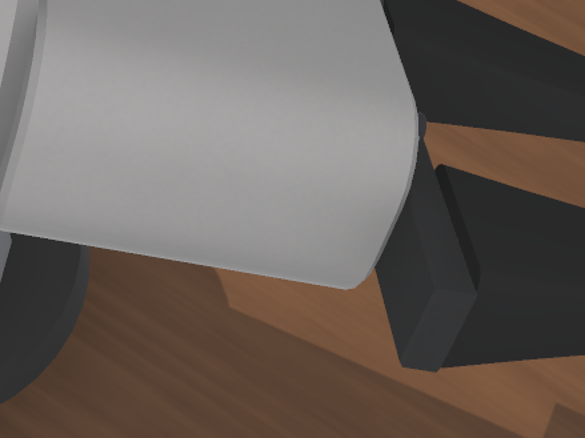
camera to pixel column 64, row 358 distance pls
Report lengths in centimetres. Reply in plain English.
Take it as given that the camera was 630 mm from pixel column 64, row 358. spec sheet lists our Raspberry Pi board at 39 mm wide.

Relative to the camera, pixel column 64, row 358 sits at a depth of 63 cm.

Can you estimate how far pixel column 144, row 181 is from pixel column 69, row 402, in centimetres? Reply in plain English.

Pixel column 69, row 402 and pixel column 144, row 181 are 44.5 cm apart.

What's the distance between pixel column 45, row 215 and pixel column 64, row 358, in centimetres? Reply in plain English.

Measured in 3D, the distance from pixel column 45, row 215 to pixel column 64, row 358 is 44.5 cm.

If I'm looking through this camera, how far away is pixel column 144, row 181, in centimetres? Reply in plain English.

The scene depth at pixel column 144, row 181 is 19.2 cm.

